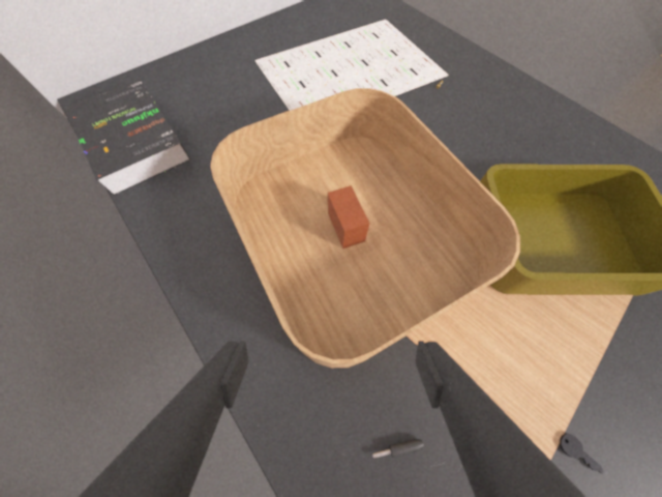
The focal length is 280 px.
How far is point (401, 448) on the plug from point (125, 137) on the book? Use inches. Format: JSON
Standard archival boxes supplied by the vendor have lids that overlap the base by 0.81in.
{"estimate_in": 20.6}
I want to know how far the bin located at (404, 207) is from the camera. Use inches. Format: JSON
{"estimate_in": 15.2}
